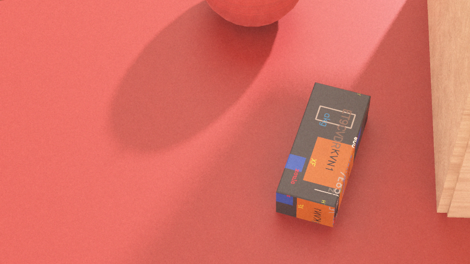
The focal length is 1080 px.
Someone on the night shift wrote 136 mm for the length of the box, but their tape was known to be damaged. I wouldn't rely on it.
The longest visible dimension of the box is 101 mm.
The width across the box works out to 44 mm.
